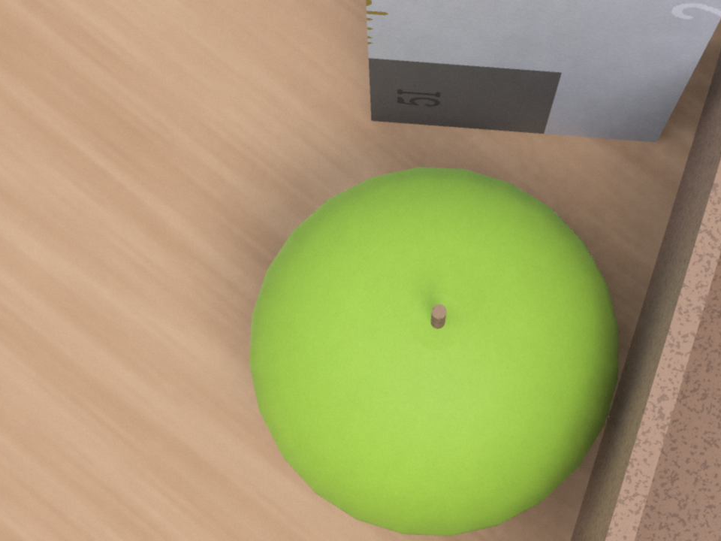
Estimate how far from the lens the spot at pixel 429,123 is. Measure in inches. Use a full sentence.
The distance between the lens and the spot at pixel 429,123 is 15.5 in.
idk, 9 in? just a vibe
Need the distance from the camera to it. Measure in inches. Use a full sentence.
The spot at pixel 429,123 has a depth from the camera of 15.5 in.
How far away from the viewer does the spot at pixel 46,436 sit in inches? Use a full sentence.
Along the camera's viewing axis, the spot at pixel 46,436 is 15.1 in out.
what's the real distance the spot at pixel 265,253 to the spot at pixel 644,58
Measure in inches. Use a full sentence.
The straight-line distance between the spot at pixel 265,253 and the spot at pixel 644,58 is 3.7 in.
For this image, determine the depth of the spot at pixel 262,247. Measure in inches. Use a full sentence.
The distance between the lens and the spot at pixel 262,247 is 15.4 in.
